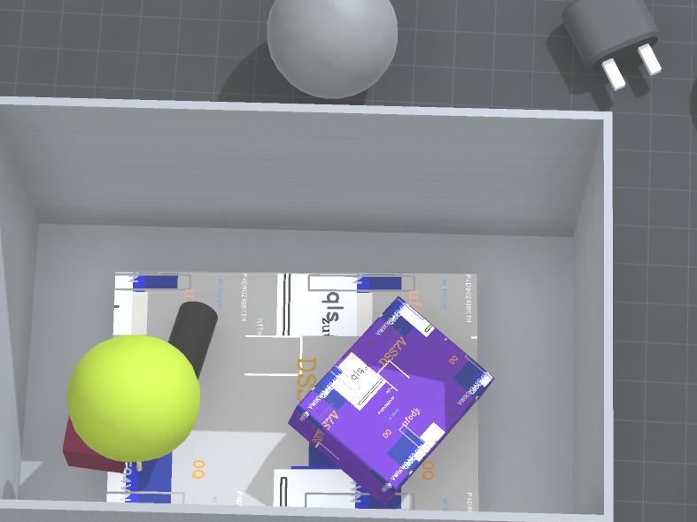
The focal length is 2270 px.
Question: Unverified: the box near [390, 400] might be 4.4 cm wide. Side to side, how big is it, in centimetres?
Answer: 8.7 cm

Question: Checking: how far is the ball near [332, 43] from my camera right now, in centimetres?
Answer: 119.8 cm

